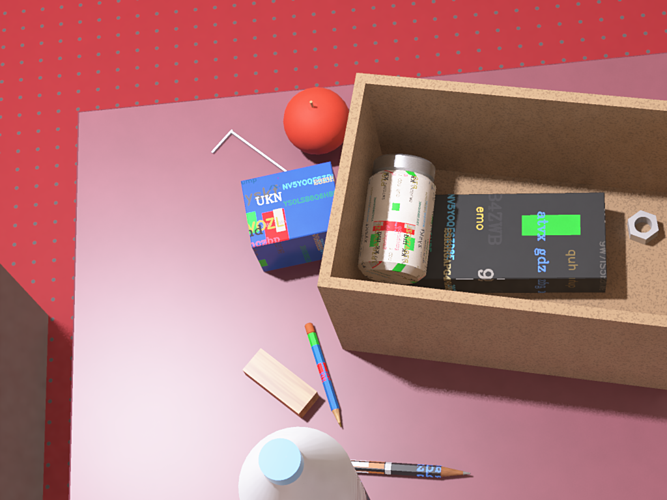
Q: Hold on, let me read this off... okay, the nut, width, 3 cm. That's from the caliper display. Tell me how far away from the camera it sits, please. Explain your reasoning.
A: Real size ~ 3.0 cm (given)
Edge pixels: (627, 222), (657, 232)
Size in the image = sqrt((657 - 627)**2 + (232 - 222)**2) = 32 px
Focal length ~ 1500 px
Depth = focal length * real size / size in the image = 1500 * 3.0 / 32 = 140.6 cm
